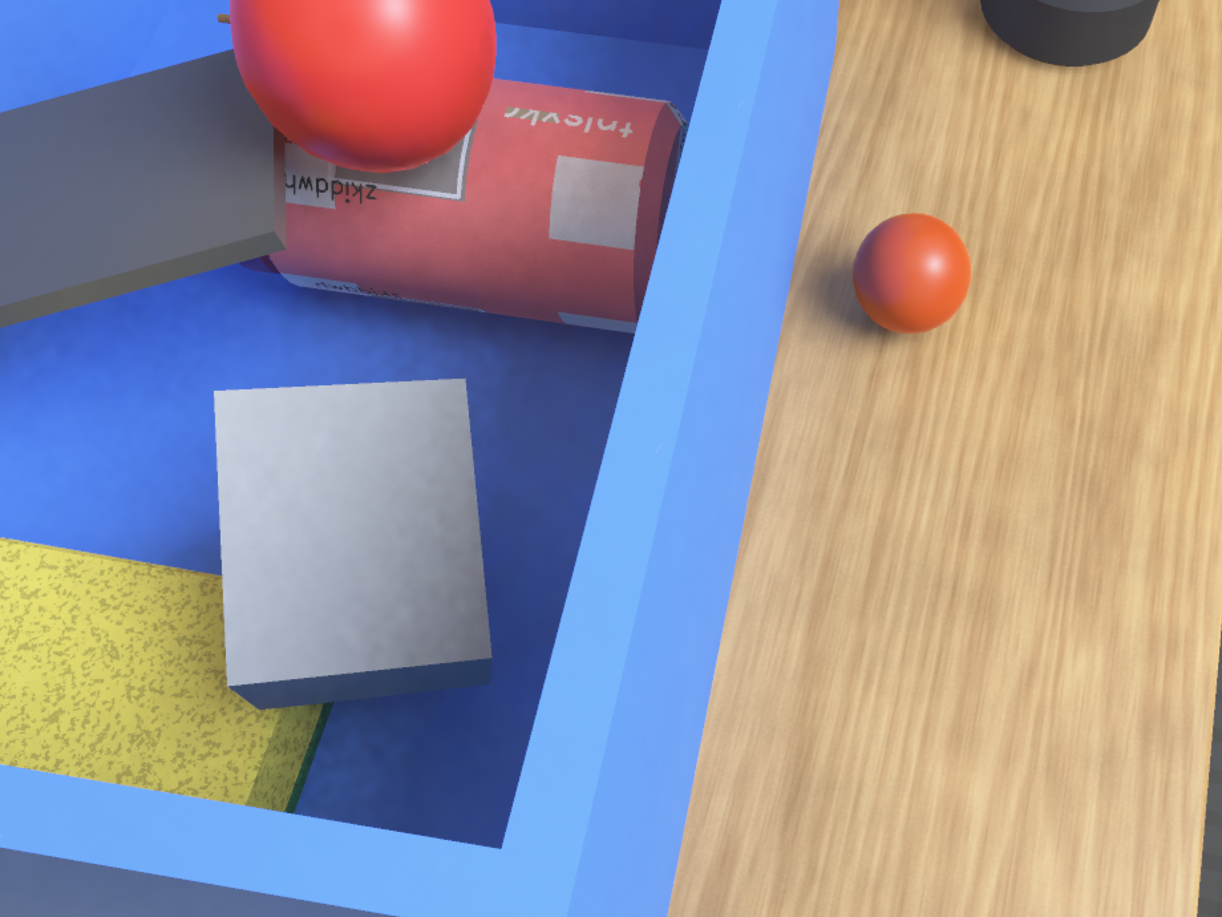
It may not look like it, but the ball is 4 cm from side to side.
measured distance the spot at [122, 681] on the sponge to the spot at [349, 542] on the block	9 cm.
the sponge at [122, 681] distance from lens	34 cm.
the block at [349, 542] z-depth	31 cm.
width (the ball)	4 cm.
